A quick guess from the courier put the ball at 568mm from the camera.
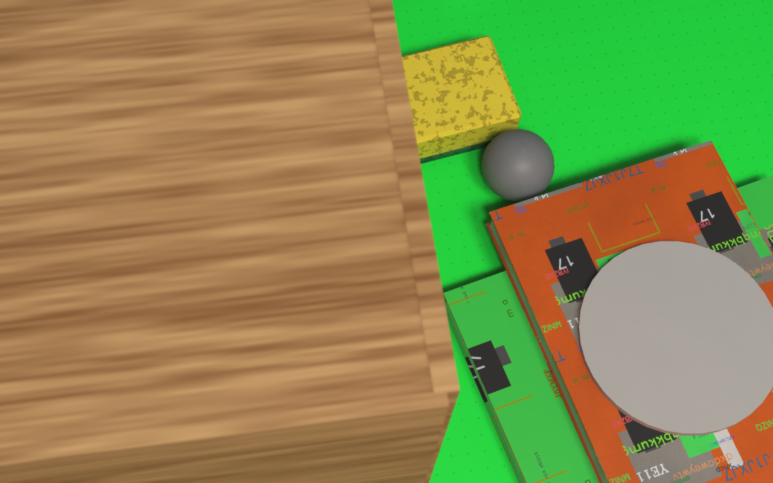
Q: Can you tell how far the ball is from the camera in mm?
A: Estimated at 616mm.
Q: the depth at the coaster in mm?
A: Looks like 582mm.
